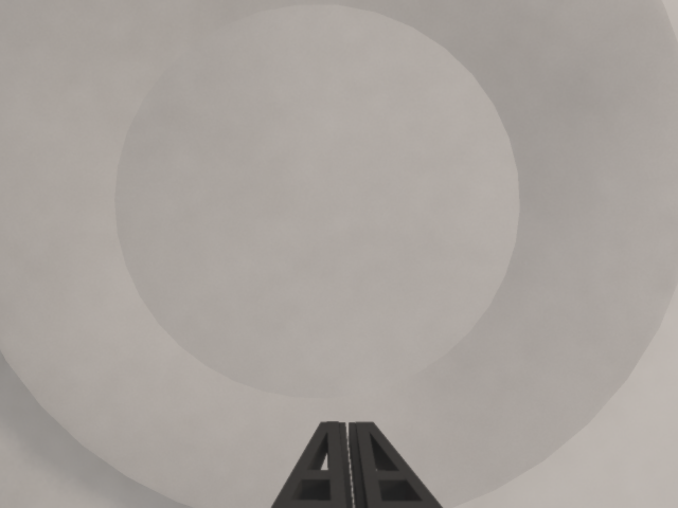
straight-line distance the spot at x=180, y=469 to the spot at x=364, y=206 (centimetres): 13.1
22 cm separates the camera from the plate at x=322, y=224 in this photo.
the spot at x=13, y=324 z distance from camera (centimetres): 21.7
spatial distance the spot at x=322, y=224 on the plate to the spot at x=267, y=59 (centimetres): 6.1
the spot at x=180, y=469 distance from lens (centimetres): 23.9
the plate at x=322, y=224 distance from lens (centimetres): 22
